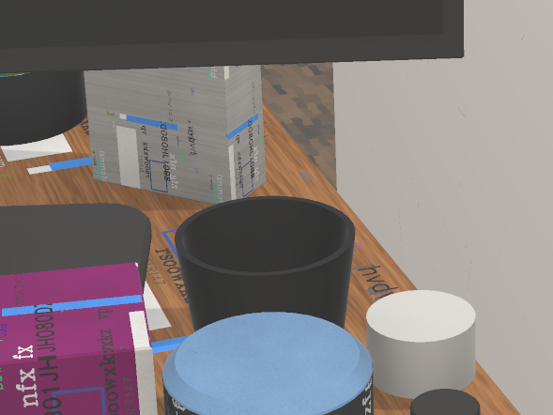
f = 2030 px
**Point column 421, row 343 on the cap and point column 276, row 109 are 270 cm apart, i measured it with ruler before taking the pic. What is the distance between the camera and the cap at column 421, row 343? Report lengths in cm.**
approx. 84 cm

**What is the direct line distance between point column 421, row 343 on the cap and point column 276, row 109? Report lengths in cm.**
270 cm

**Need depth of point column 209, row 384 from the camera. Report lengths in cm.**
approx. 62.7 cm

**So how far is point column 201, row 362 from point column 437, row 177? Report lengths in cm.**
approx. 85.2 cm

